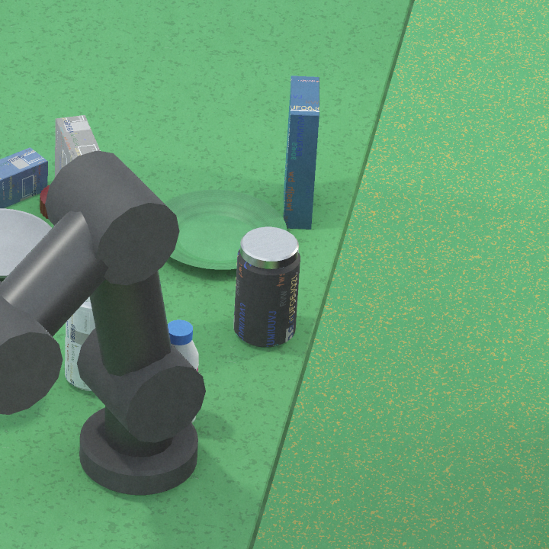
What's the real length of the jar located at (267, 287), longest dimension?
around 0.14 m
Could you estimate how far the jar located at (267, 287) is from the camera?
around 3.71 m
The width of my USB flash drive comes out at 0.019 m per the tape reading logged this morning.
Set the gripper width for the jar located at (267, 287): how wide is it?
around 0.07 m
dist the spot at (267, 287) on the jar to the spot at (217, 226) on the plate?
around 0.27 m
